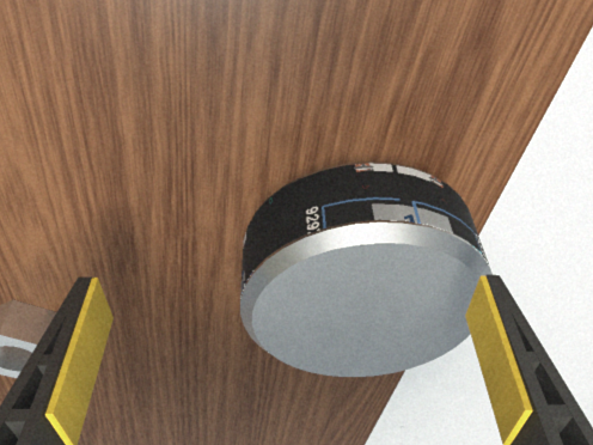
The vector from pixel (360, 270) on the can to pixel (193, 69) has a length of 75 mm.
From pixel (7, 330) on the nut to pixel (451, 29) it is 195 mm.
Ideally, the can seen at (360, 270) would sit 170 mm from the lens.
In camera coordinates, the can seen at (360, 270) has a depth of 159 mm.
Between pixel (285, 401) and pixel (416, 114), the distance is 192 mm.
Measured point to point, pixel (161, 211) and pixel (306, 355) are 73 mm apart.
